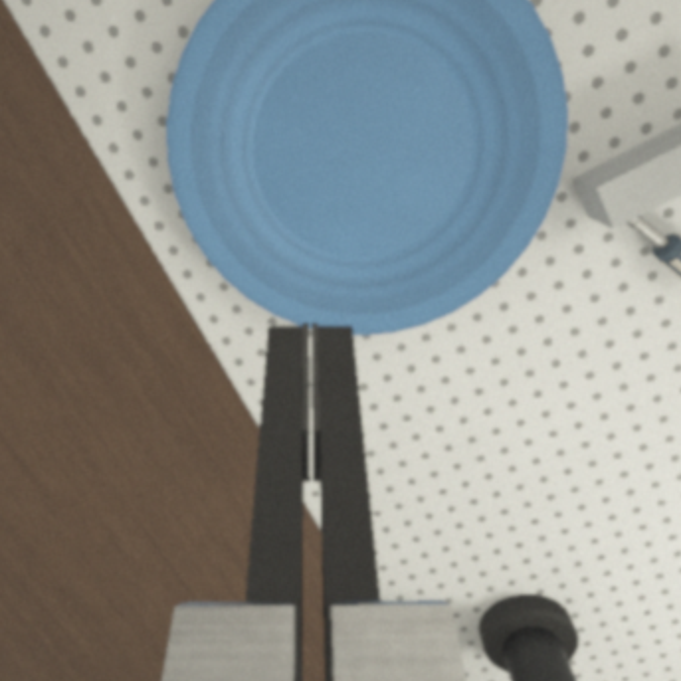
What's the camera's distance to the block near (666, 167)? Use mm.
322
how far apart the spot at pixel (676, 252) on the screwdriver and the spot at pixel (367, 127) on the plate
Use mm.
229
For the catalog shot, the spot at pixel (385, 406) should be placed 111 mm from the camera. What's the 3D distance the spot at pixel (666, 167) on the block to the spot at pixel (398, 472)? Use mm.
308
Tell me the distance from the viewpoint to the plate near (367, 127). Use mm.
341
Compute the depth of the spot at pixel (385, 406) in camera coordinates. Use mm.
444
